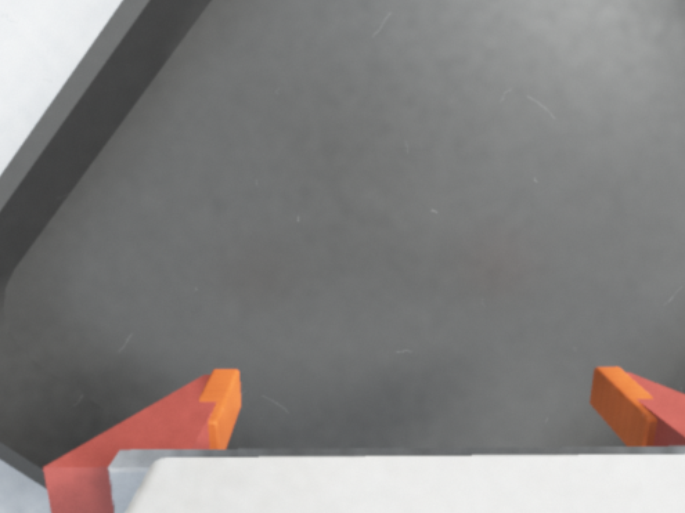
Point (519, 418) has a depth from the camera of 18.9 cm.
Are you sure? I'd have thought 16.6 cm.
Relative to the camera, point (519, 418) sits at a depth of 18.9 cm.
